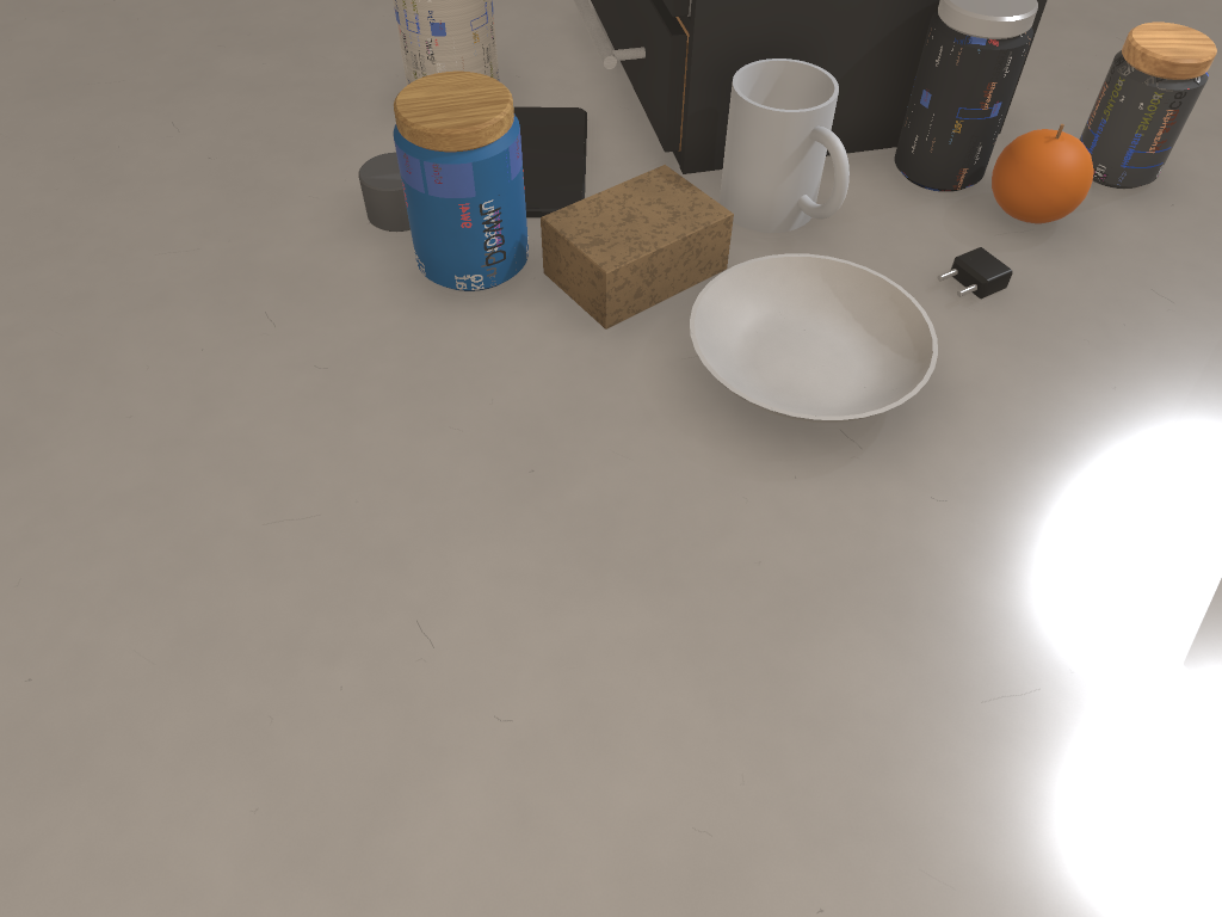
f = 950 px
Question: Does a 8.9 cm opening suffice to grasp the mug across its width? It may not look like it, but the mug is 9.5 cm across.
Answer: Nope

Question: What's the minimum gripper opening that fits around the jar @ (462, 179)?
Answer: 8.3 cm

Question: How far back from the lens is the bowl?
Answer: 68 cm

